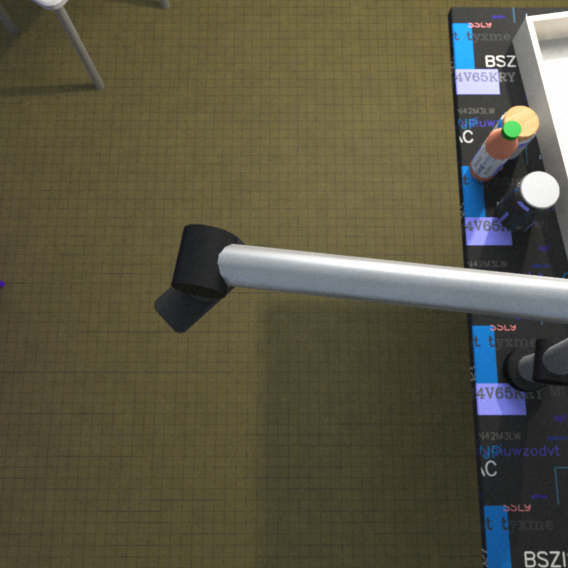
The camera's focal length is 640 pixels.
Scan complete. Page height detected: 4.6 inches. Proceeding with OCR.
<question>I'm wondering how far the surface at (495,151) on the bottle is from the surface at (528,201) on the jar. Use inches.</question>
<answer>4.1 inches</answer>
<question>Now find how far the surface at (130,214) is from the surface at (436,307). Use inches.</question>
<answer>63.9 inches</answer>
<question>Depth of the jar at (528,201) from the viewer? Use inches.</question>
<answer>42 inches</answer>
